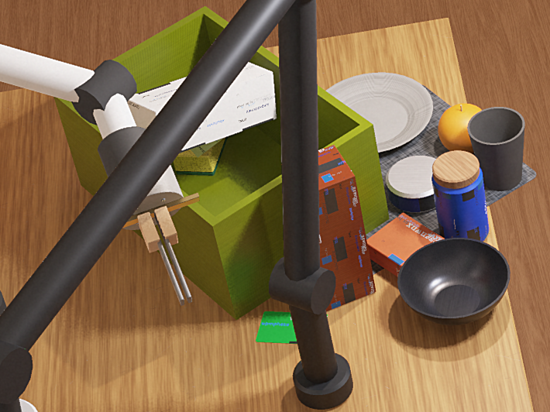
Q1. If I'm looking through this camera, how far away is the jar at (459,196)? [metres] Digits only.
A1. 2.54

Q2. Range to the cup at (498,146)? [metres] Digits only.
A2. 2.61

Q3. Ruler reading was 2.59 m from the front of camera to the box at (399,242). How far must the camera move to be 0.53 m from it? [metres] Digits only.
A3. 2.06

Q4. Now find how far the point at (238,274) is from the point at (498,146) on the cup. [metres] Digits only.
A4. 0.39

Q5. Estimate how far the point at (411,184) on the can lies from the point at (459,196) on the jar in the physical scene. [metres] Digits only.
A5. 0.14

